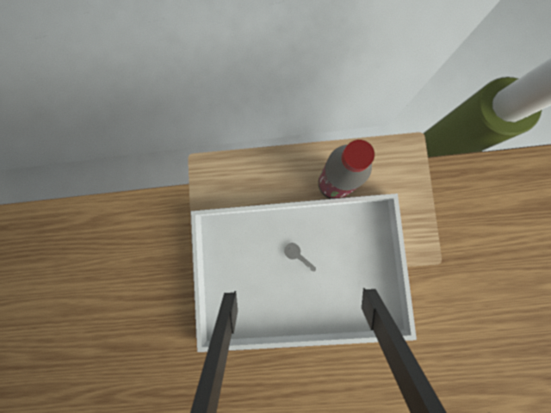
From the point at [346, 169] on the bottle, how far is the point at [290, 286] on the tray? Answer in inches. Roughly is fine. 8
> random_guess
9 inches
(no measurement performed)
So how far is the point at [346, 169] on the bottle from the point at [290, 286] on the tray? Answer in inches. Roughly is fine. 8
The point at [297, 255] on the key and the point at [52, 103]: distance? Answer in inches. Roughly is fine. 35
